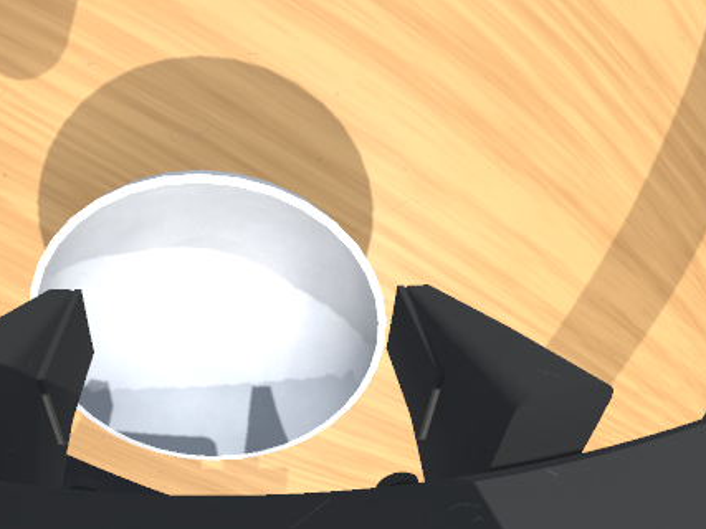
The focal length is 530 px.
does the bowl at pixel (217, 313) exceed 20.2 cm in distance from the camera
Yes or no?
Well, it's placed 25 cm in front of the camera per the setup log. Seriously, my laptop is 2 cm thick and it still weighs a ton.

Yes.

